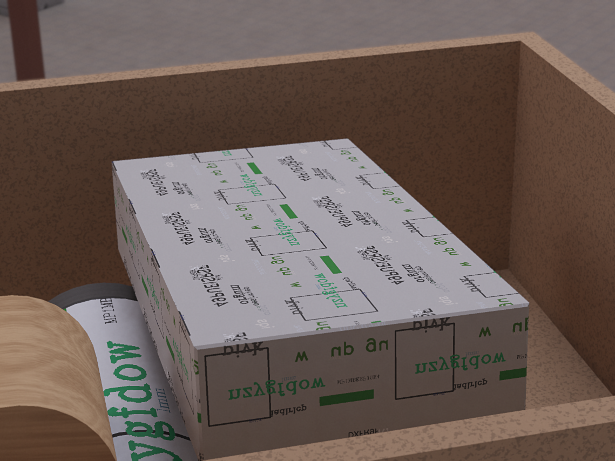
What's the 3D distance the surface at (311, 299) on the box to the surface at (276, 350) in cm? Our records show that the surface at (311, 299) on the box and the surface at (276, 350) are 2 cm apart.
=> 2 cm
